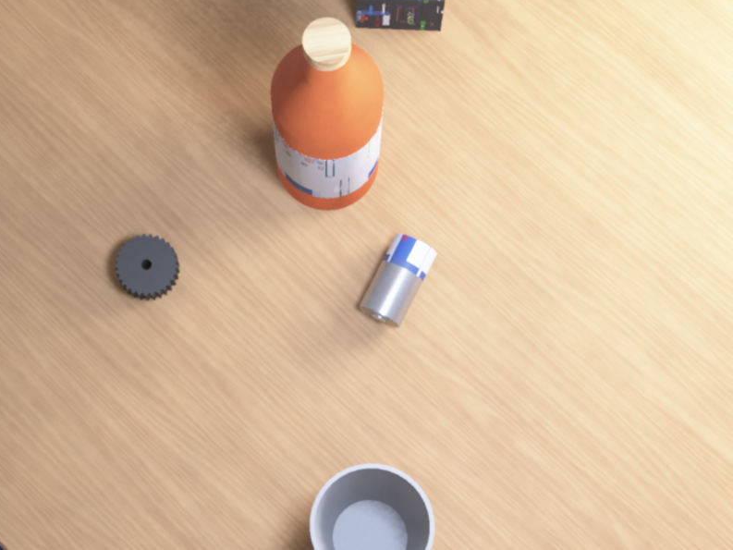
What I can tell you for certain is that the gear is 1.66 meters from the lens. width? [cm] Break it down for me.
Distance ~ 166.0 cm (as stated)
Opposite edges: (115, 271), (178, 262)
Size in the image = sqrt((178 - 115)**2 + (271 - 262)**2) = 64 px
Focal length ~ 2310 px
Real size = distance * size in the image / focal length = 166.0 * 64 / 2310 = 4.6 cm
